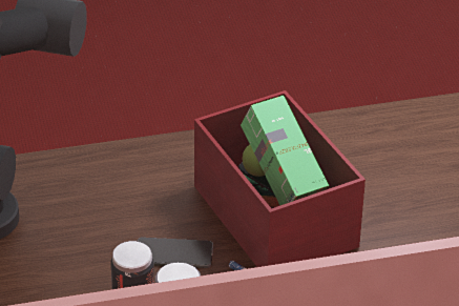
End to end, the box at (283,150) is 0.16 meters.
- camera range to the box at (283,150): 2.44 meters
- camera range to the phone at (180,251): 2.52 meters
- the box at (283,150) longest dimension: 0.16 meters
